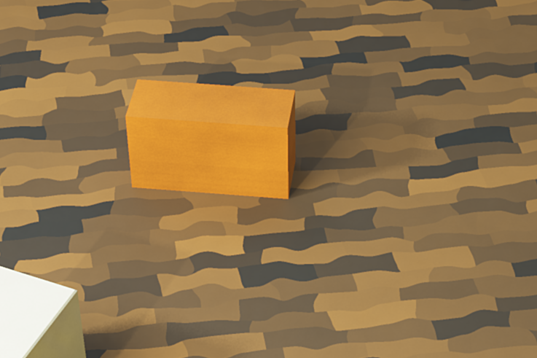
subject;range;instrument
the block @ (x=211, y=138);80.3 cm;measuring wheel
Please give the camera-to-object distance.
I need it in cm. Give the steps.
Distance = 80.3 cm, as given
Answer: 80.3 cm
